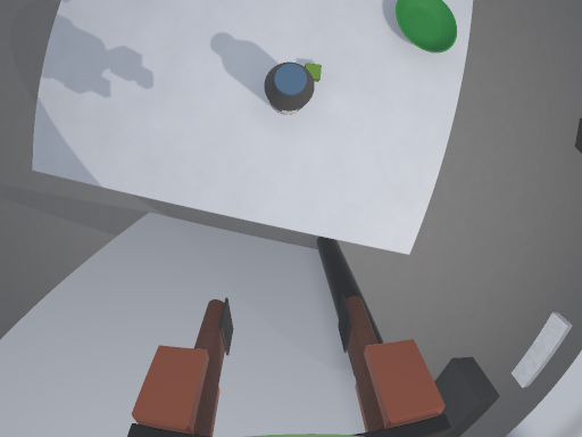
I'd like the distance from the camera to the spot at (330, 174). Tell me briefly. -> The camera is 40.5 centimeters from the spot at (330, 174).
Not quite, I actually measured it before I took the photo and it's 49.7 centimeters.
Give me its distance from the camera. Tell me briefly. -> 49.7 centimeters.
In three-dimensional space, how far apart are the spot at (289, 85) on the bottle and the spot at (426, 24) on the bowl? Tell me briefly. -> 37 centimeters
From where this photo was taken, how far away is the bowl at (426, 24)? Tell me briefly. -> The camera is 39.8 centimeters from the bowl at (426, 24).
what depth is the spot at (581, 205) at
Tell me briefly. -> That's 147.3 centimeters.
